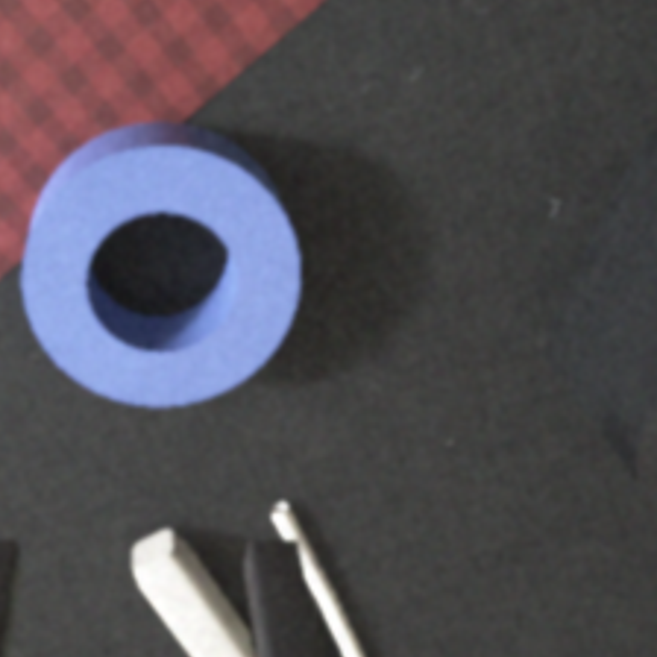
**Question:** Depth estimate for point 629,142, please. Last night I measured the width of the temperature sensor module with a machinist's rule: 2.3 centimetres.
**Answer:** 25.3 centimetres

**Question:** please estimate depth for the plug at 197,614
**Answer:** 27.2 centimetres

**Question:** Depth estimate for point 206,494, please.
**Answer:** 27.4 centimetres

